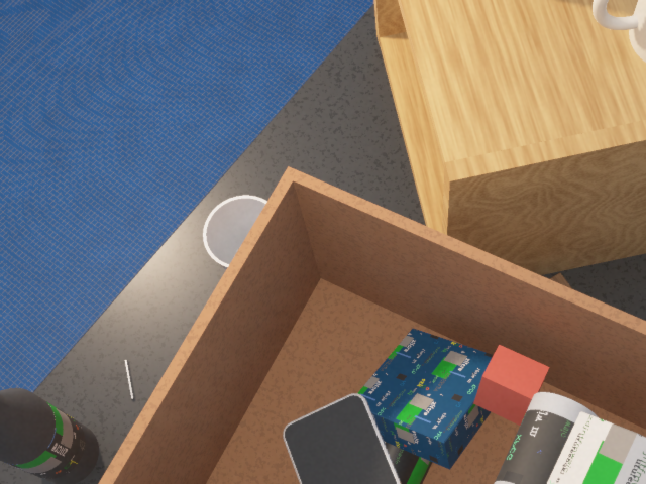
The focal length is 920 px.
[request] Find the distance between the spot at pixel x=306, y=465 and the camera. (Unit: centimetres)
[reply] Relative to the camera, the spot at pixel x=306, y=465 sits at a depth of 76.2cm.
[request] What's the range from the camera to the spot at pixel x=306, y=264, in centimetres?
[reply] The range from the camera to the spot at pixel x=306, y=264 is 86.7cm.
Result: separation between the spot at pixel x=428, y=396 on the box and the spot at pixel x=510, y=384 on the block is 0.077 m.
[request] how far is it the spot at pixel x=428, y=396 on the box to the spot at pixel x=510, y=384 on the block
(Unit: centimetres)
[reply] Measured in 3D, the distance from the spot at pixel x=428, y=396 on the box to the spot at pixel x=510, y=384 on the block is 7.7cm.
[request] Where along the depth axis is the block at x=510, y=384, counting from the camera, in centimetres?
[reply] The block at x=510, y=384 is at a depth of 71.3cm.
